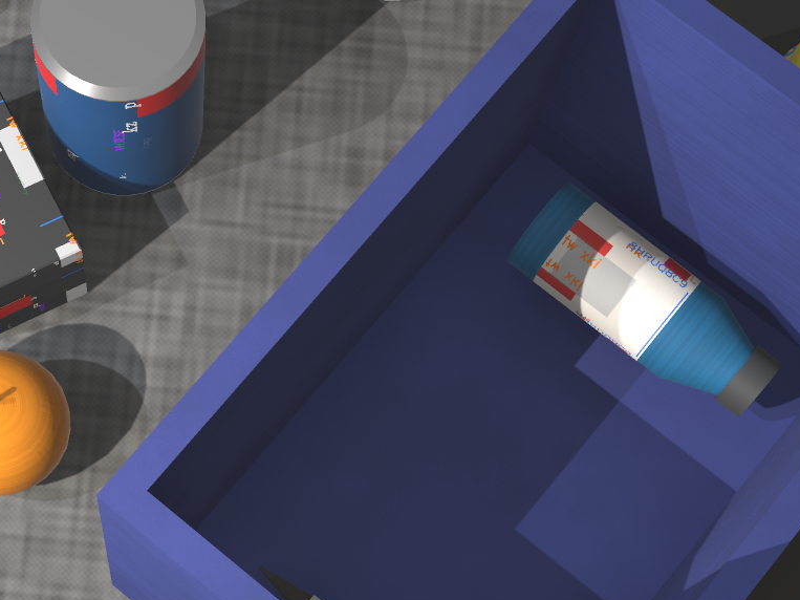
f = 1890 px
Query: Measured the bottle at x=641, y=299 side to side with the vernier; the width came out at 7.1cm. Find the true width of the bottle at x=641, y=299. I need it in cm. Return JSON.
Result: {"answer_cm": 7.1}
